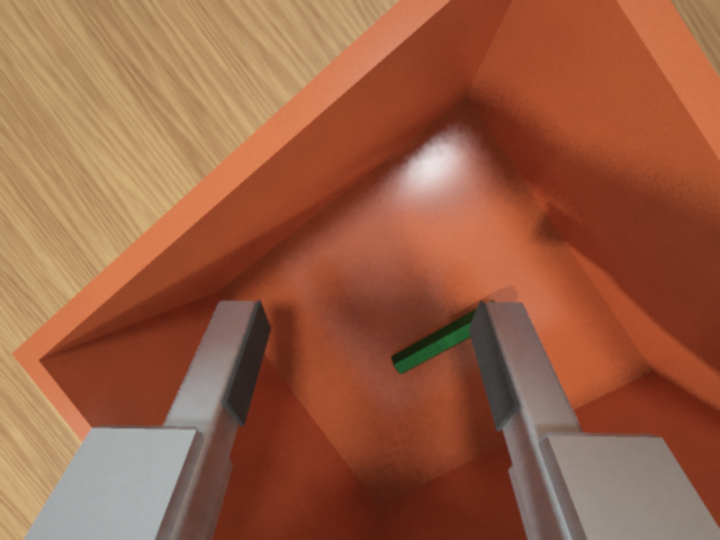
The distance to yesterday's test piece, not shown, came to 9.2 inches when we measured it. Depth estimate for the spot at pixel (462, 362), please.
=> 5.5 inches, roughly.
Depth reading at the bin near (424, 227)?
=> Roughly 5.2 inches from the viewpoint.
